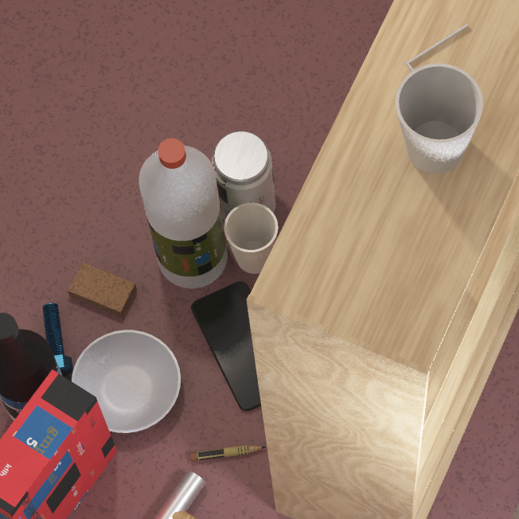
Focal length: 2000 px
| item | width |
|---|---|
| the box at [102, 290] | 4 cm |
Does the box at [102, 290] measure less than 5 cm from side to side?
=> yes
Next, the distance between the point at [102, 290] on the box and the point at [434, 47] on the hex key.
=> 69 cm
